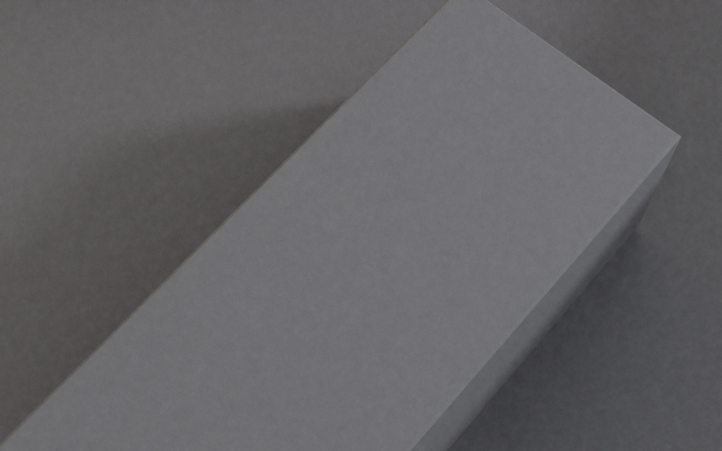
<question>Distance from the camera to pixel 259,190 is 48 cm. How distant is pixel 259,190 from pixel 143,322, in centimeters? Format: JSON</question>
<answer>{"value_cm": 5.3}</answer>
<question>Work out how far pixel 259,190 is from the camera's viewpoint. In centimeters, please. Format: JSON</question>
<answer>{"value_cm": 48}</answer>
